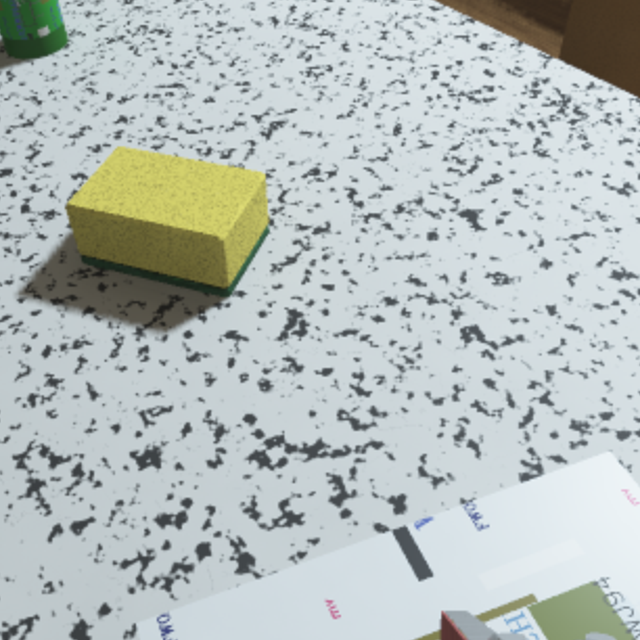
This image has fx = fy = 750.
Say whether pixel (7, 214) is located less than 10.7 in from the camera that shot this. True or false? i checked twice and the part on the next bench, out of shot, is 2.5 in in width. False
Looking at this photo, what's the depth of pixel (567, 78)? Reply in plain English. 21.3 in, roughly.
